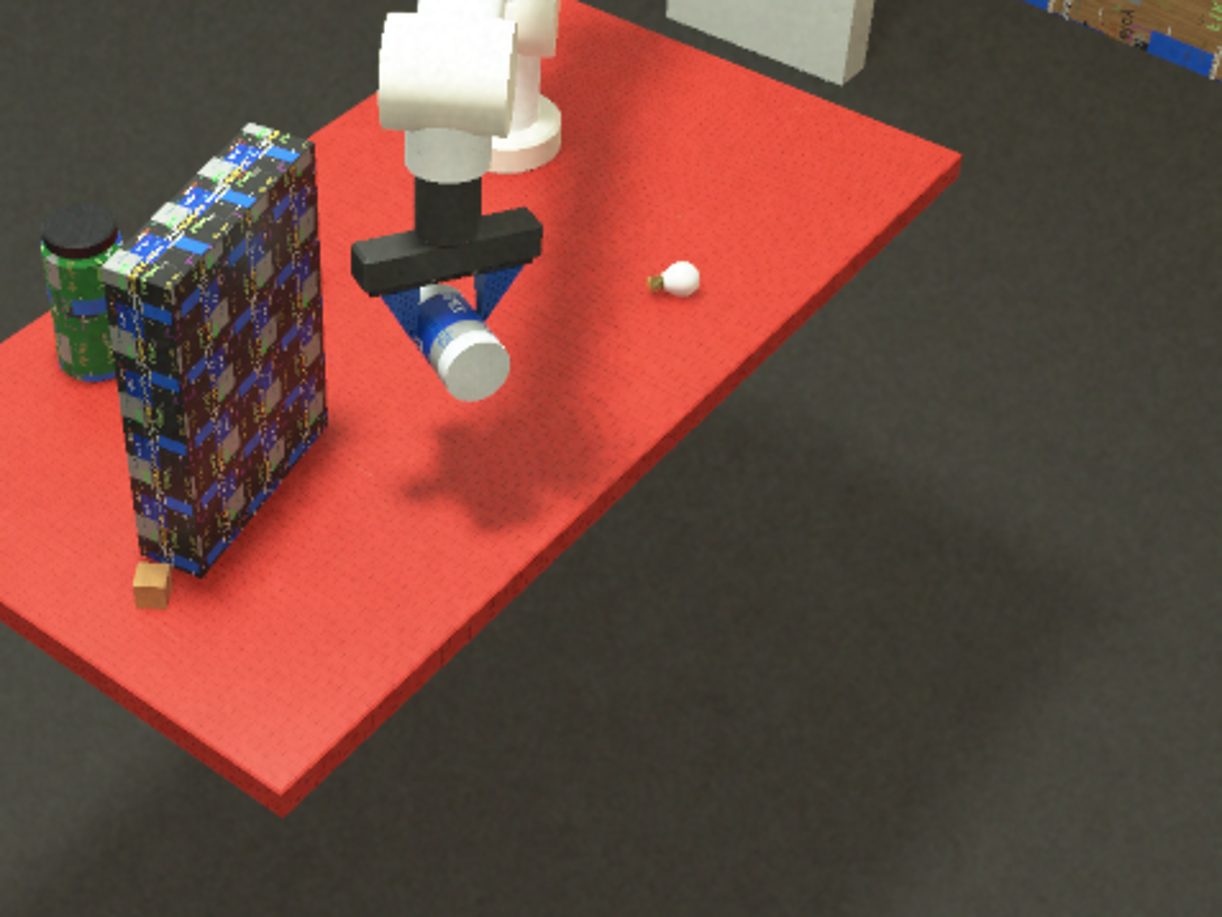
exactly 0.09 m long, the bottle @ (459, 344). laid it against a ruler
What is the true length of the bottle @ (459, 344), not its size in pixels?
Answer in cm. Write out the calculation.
Physical size ~ 9.0 cm (as stated)
So the length is 9.0 cm.
